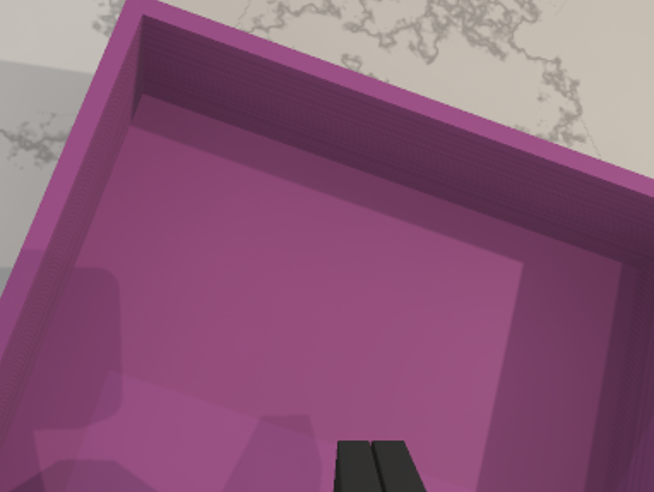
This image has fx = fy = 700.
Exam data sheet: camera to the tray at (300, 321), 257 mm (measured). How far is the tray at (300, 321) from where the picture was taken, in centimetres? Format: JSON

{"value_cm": 25.7}

